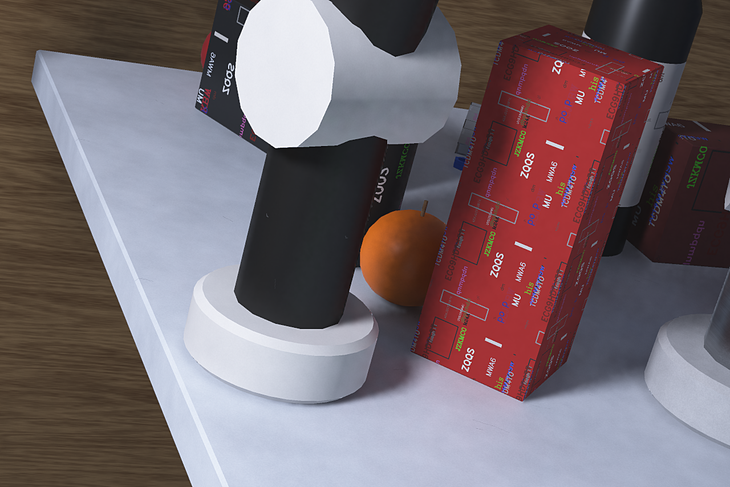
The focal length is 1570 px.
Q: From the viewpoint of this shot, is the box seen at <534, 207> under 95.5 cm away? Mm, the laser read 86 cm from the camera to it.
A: yes
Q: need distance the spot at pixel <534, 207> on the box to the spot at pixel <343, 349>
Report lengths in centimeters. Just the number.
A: 13.4
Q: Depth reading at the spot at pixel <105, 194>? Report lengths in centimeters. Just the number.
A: 102.1
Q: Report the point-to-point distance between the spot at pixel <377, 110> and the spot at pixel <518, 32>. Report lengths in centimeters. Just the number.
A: 102.9
